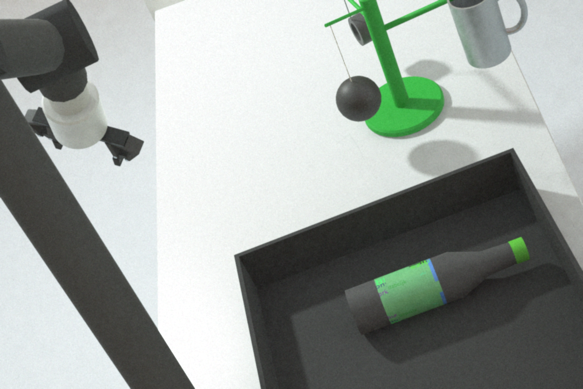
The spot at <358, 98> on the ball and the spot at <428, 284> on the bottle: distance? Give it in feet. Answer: approximately 1 ft
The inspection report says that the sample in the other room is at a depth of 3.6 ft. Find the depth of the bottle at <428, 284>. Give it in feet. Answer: approximately 4.1 ft
